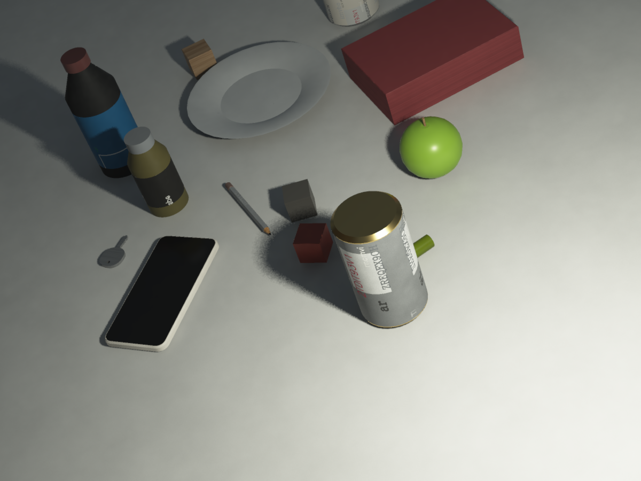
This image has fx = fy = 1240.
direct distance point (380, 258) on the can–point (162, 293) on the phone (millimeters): 279
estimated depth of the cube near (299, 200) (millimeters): 1285
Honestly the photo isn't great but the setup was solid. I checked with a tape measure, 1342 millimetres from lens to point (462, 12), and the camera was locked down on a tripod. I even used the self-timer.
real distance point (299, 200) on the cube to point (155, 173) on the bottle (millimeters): 155
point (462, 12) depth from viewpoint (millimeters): 1342
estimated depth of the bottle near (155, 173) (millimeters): 1259
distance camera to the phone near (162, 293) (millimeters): 1206
